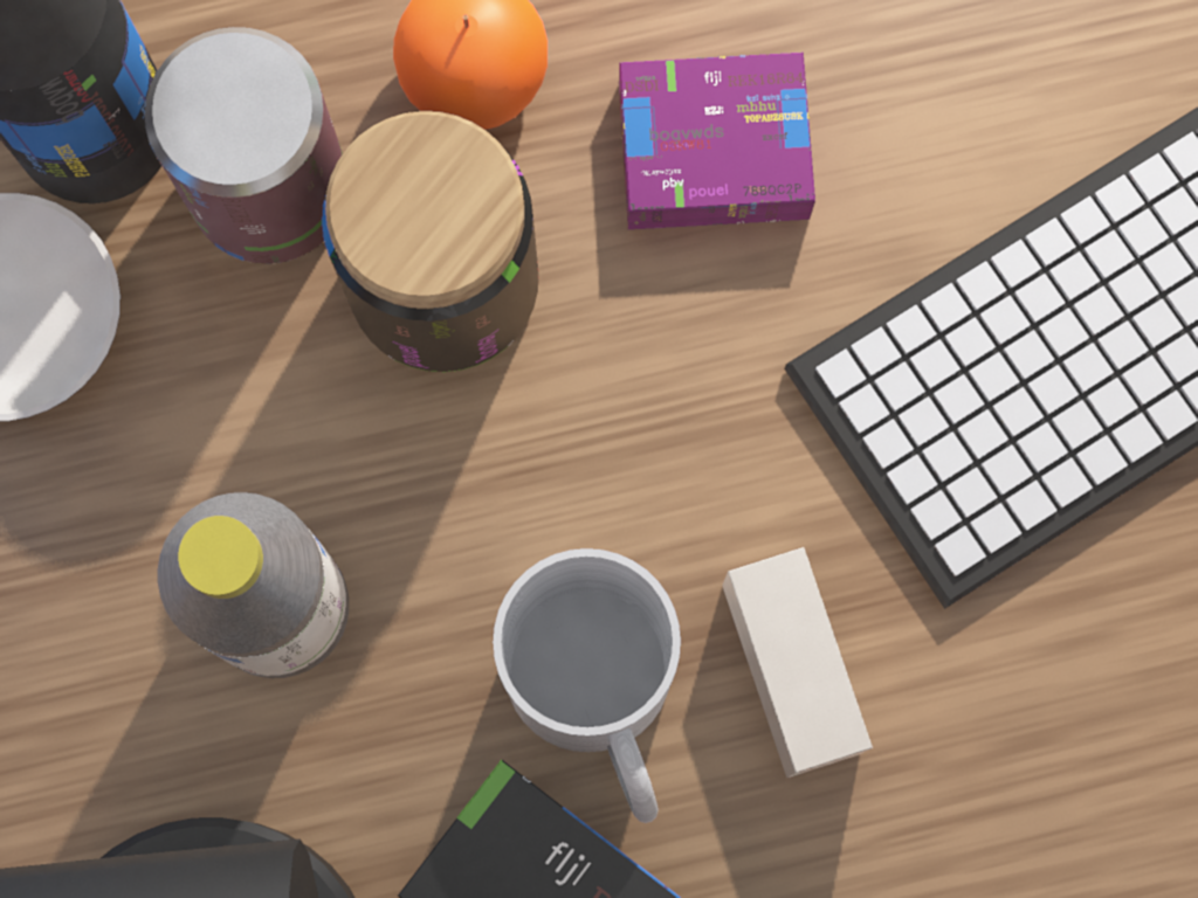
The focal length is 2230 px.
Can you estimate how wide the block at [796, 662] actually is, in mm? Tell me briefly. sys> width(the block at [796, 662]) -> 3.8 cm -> Based on your figure, 38mm.
